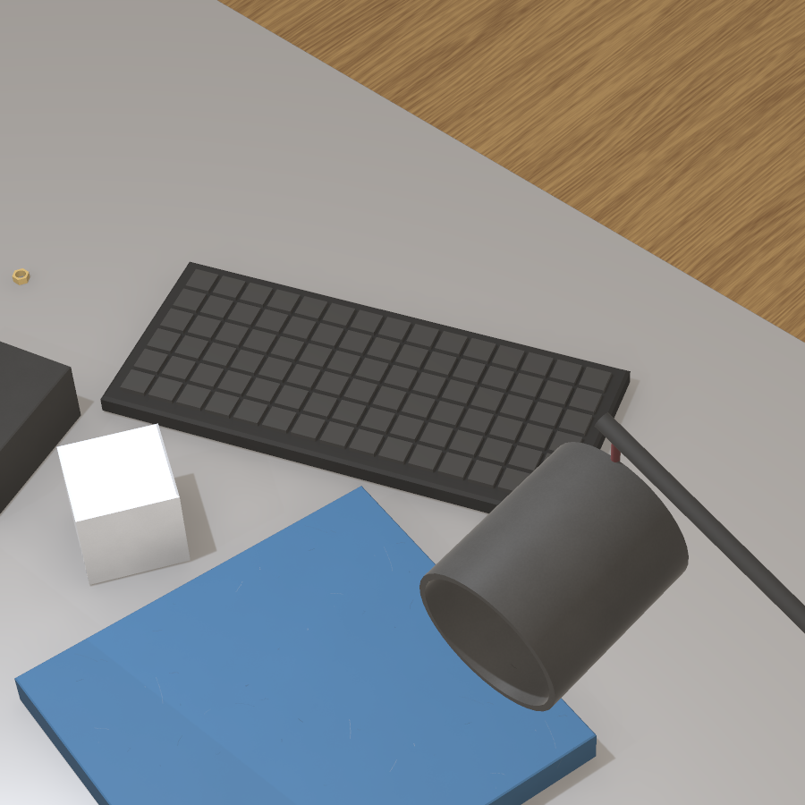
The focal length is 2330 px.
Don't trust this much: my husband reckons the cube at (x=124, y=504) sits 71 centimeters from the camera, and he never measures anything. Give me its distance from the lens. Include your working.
Physical size ≈ 6.0 cm
Edge pixels: (73, 515), (177, 491)
Size in pixels = √((177 - 73)² + (515 - 491)²) = 107 px
Depth = focal length · physical size / size in pixels = 2330 · 6.0 / 107 = 130.7 cm
